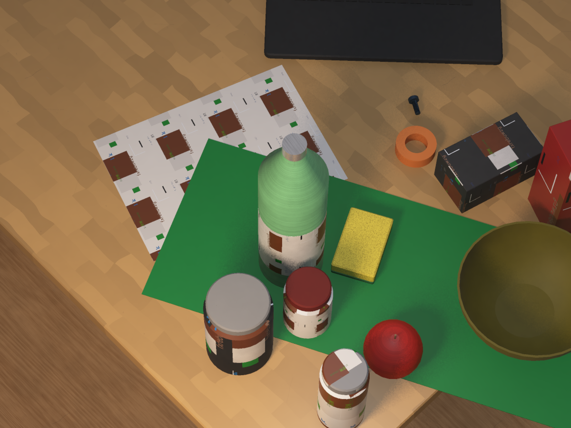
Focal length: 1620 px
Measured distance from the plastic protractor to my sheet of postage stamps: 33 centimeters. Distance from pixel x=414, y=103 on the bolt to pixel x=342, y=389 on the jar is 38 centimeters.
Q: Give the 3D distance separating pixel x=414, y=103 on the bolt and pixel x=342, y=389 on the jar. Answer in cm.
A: 38 centimeters
